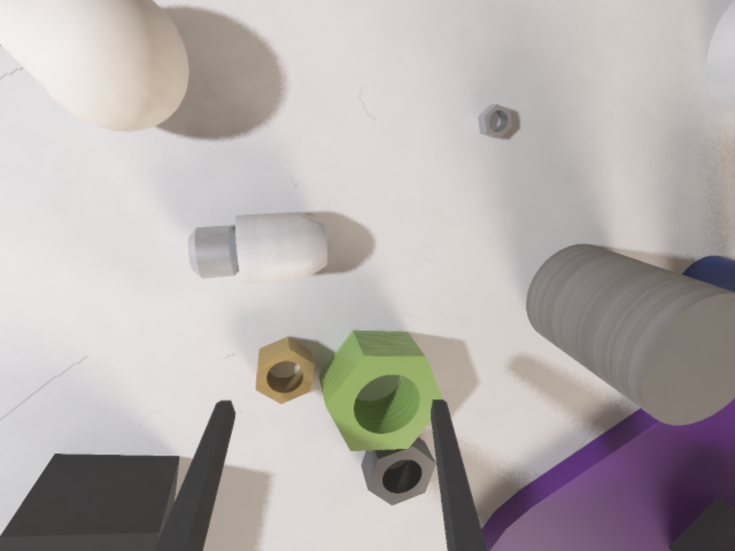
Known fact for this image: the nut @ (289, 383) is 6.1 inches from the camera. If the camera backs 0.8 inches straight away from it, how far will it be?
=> 6.9 inches.
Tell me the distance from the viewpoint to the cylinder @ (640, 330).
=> 4.8 inches.
